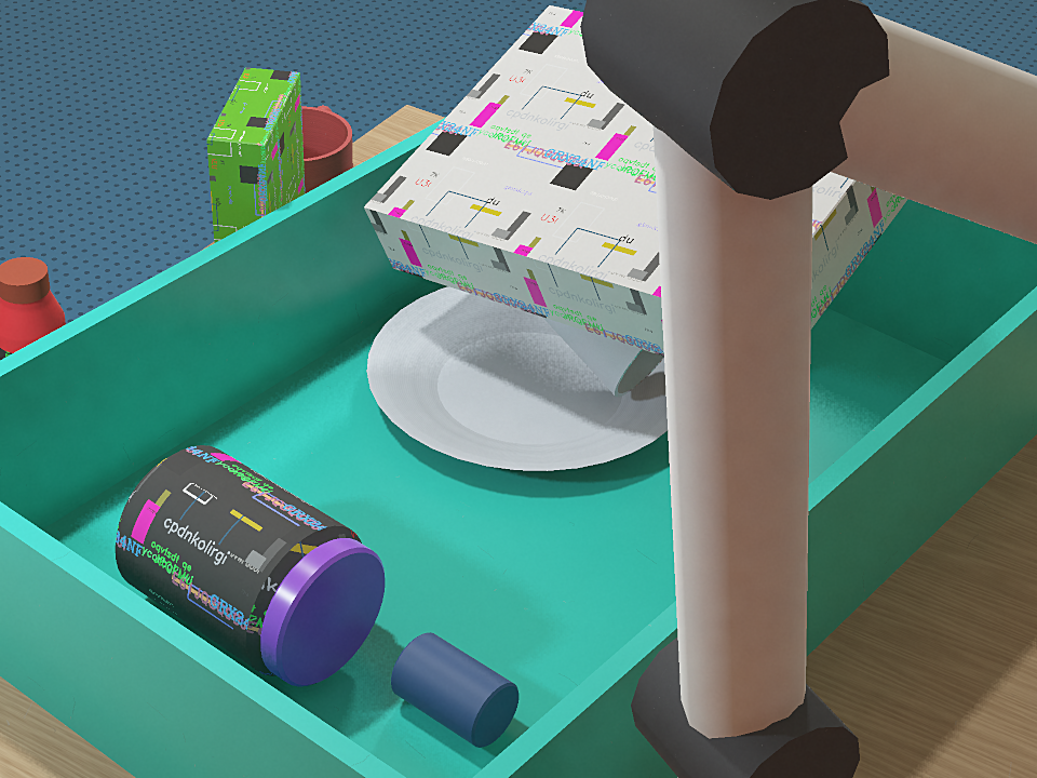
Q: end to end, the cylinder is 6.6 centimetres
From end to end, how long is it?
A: 6.6 centimetres.
